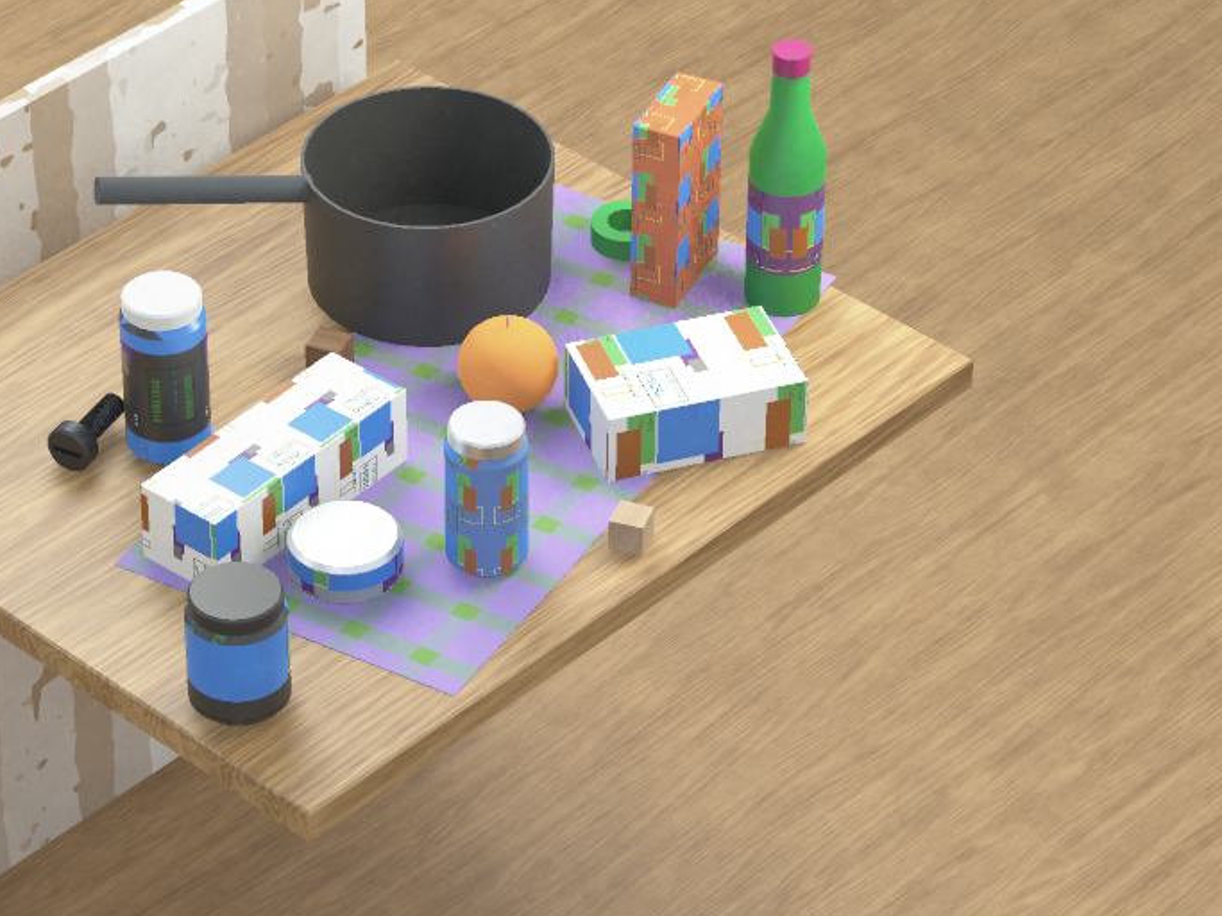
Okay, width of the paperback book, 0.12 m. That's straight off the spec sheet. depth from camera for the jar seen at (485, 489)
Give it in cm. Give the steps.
Physical span ≈ 6.0 cm
Opposite edges: (444, 489), (526, 489)
Apparent span = 526 - 444 = 82 px
Focal length ≈ 4770 px
Distance = focal length * physical span / apparent span = 4770 * 6.0 / 82 = 349.0 cm
